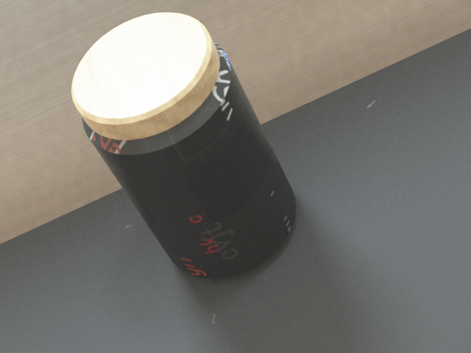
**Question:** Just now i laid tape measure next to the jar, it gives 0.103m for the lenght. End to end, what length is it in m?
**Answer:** 0.103m

